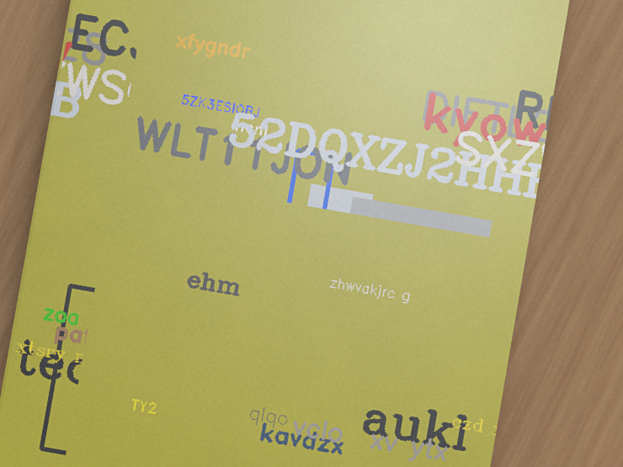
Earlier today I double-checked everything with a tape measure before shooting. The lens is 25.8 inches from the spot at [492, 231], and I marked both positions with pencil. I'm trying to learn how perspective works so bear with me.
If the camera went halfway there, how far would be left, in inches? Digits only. 12.9
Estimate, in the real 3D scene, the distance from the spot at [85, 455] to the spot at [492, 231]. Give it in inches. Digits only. 6.1
